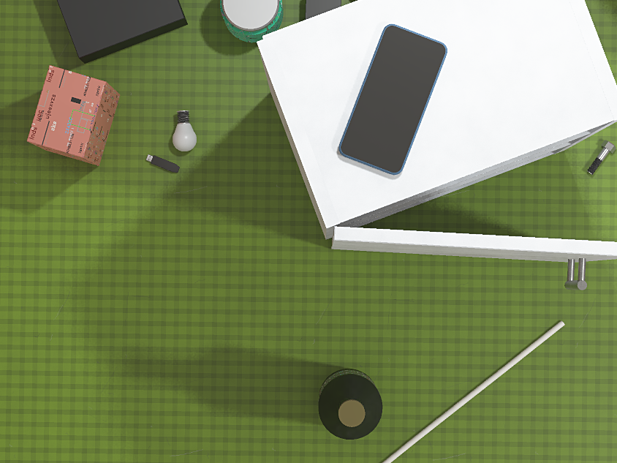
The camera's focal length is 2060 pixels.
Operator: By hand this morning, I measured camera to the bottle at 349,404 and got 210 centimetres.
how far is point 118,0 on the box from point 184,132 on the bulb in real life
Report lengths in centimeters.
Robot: about 17 centimetres
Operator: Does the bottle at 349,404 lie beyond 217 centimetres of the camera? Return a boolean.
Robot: false
